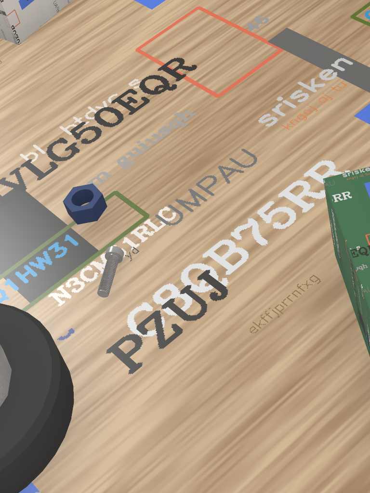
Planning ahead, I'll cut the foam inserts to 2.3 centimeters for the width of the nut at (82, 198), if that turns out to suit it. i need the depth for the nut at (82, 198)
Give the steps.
Real size ≈ 2.8 cm
Endpoints: (67, 211), (103, 196)
Size in pixels = sqrt((103 - 67)^2 + (211 - 196)^2) = 39 px
Focal length ≈ 990 px
Distance from the camera = focal length * real size / size in pixels = 990 * 2.8 / 39 = 71.1 cm
